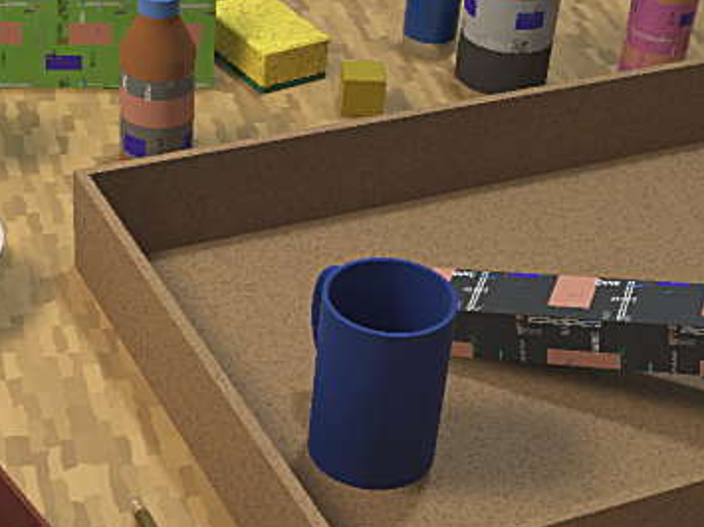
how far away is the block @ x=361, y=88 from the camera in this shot The block @ x=361, y=88 sits about 1309 millimetres away.
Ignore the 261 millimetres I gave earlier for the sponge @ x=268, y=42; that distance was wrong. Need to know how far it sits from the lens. About 1334 millimetres from the camera.
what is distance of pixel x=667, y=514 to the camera Maybe 883 millimetres.
